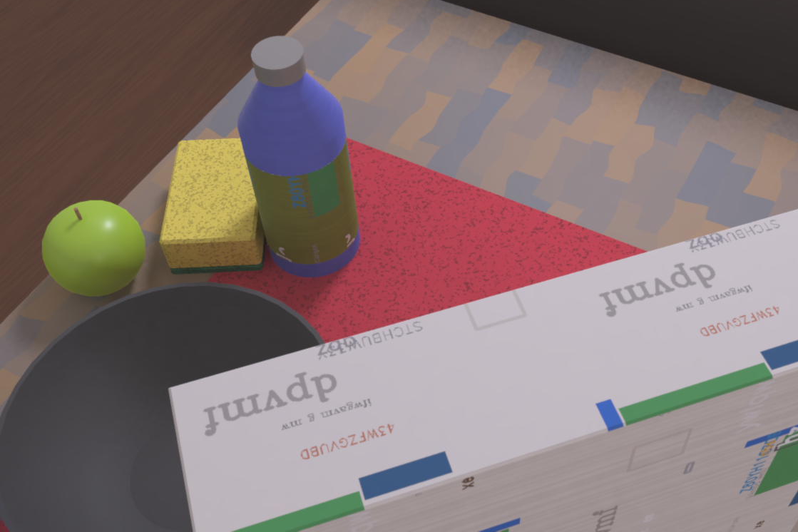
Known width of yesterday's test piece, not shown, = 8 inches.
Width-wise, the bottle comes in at 2.5 inches.
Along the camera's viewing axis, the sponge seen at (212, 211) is 25.8 inches out.
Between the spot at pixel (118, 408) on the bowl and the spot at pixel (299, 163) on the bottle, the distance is 7.3 inches.
